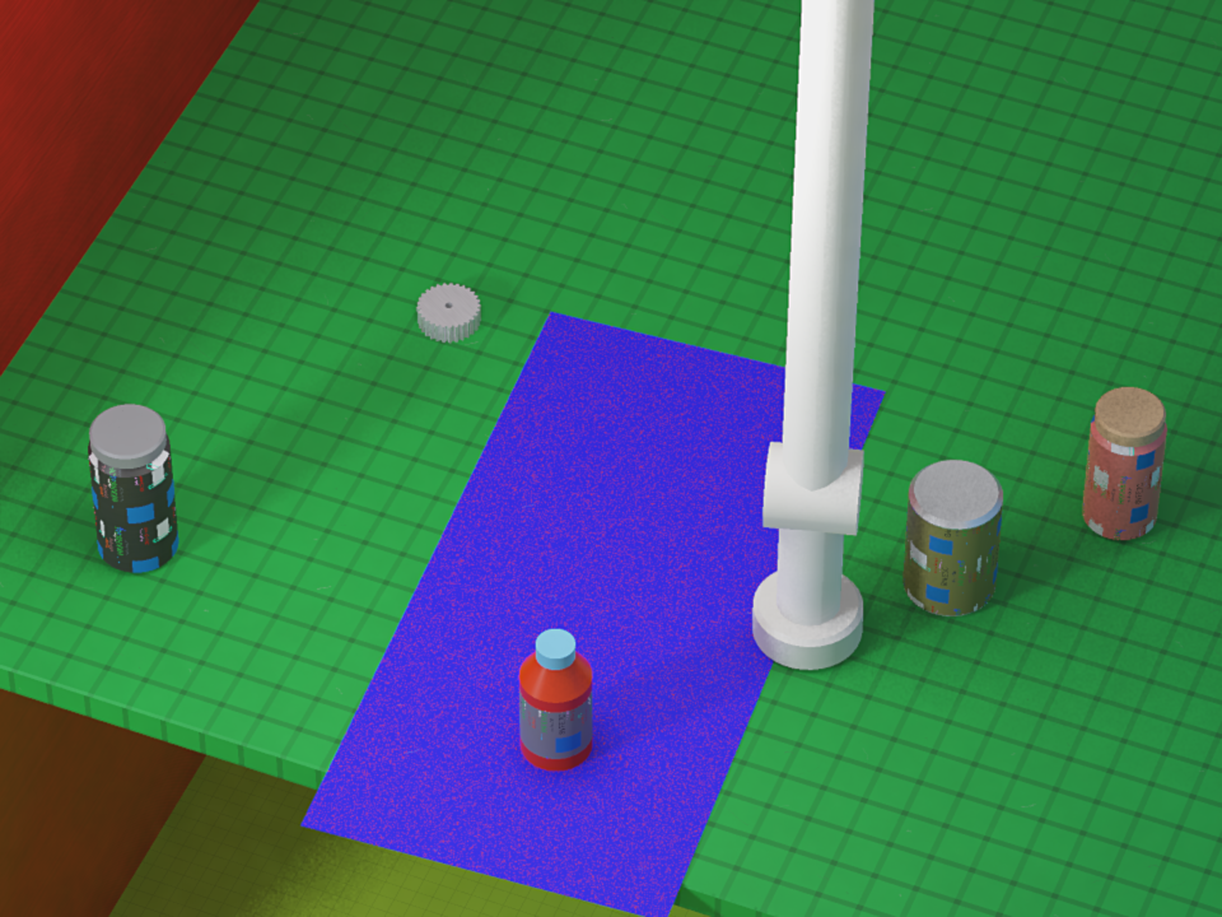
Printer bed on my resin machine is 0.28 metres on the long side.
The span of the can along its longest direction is 0.13 metres.
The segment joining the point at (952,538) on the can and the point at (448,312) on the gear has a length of 0.52 metres.
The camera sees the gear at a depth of 4.24 metres.
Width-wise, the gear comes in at 0.05 metres.
